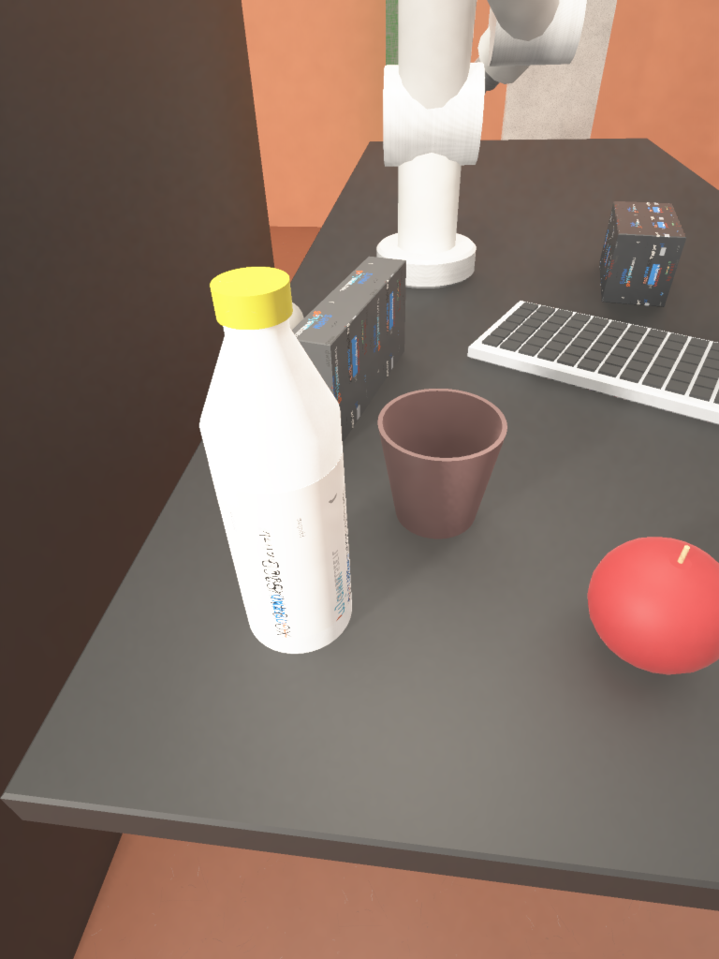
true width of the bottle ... 6 cm
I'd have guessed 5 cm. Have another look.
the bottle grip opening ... 6 cm
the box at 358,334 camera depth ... 45 cm
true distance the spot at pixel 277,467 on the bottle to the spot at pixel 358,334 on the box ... 24 cm
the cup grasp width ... 7 cm
